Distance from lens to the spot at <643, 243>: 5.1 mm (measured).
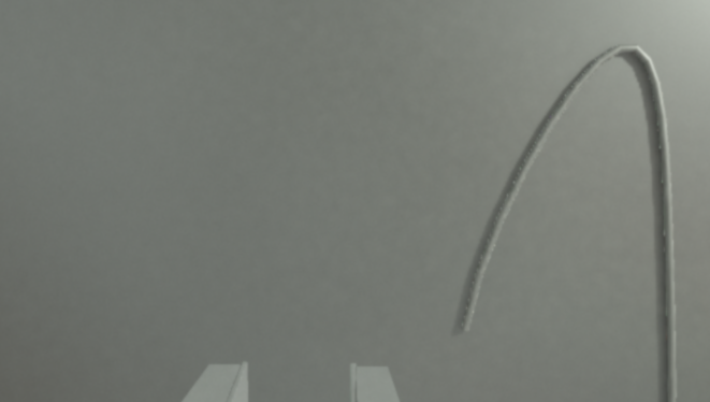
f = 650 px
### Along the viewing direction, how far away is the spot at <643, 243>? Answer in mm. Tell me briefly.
I think there's been a mix-up: it looks like 304 mm, not 5.1 mm.

